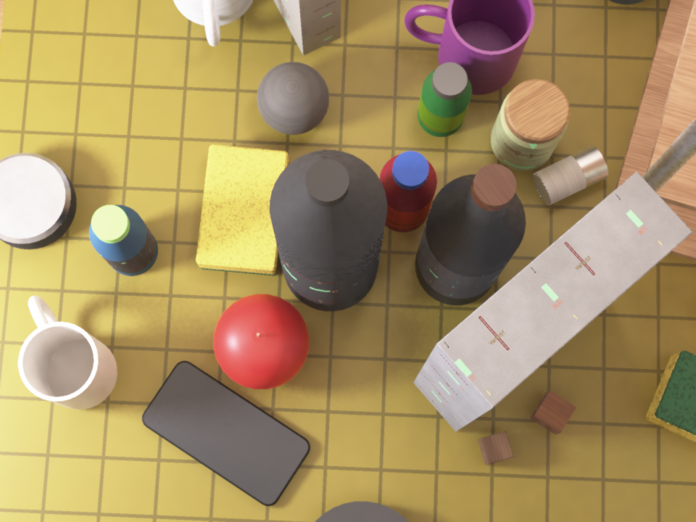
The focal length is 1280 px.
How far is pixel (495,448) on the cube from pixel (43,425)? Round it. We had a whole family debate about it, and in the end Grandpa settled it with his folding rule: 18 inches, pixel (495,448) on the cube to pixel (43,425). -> 18 inches
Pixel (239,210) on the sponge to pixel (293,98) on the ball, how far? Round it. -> 5 inches
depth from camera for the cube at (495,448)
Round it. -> 50 inches
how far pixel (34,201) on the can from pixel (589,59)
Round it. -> 24 inches
